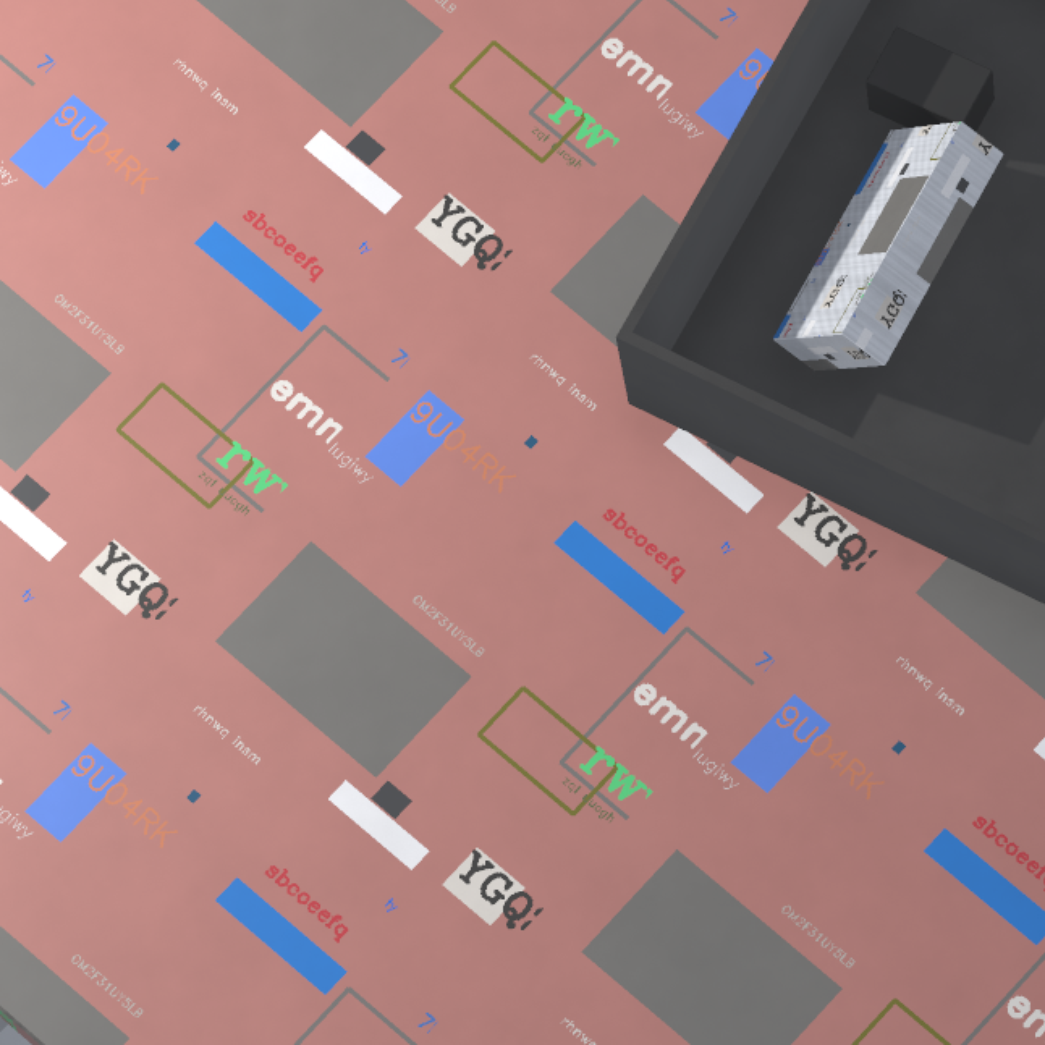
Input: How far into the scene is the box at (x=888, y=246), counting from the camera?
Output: 548 centimetres
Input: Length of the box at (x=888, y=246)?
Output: 19 centimetres
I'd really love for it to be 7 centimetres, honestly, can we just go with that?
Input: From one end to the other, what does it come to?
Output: 19 centimetres
